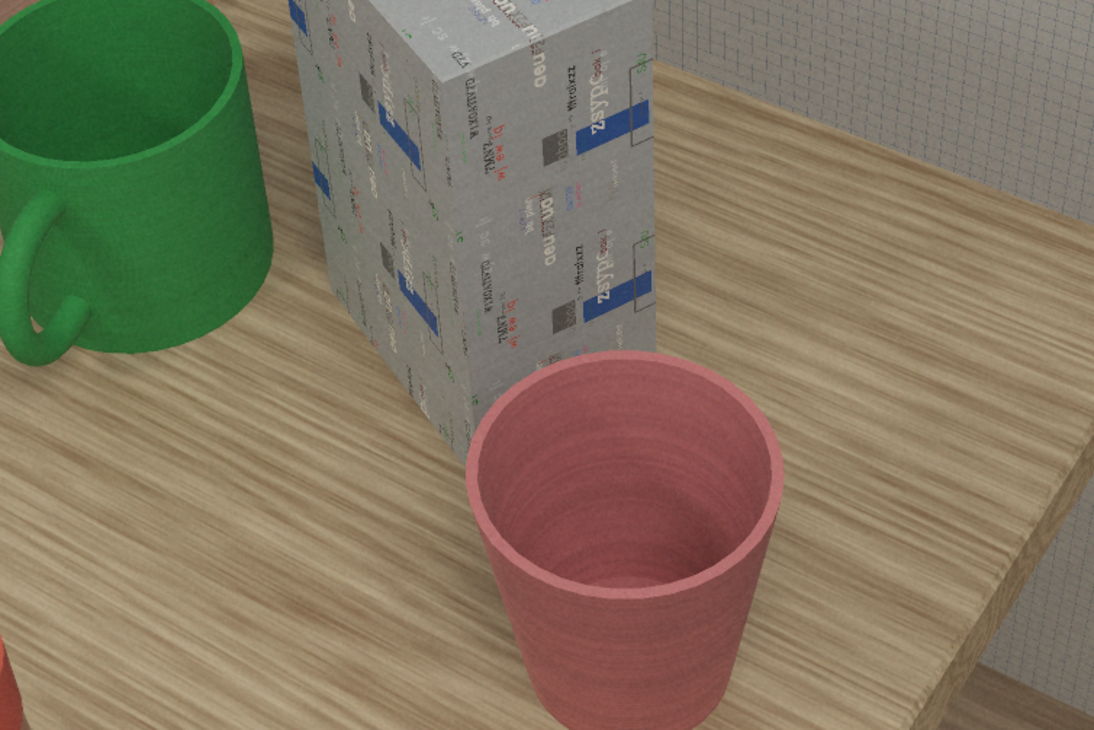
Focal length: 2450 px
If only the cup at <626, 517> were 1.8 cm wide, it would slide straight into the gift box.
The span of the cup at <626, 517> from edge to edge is 7.3 cm.
